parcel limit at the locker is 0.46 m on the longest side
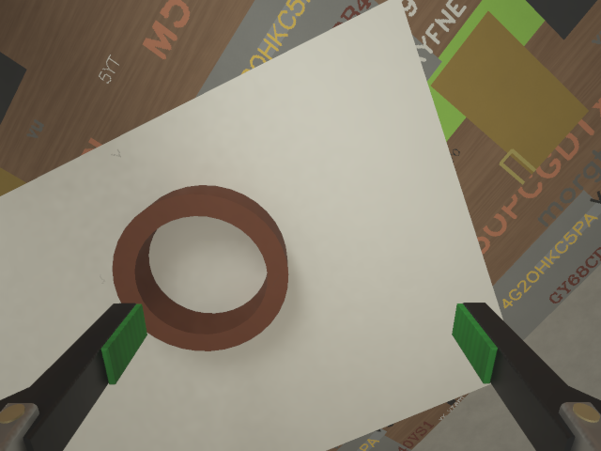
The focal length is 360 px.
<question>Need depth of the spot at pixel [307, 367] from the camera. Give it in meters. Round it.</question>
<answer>0.26 m</answer>
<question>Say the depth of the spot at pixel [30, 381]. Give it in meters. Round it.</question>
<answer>0.25 m</answer>
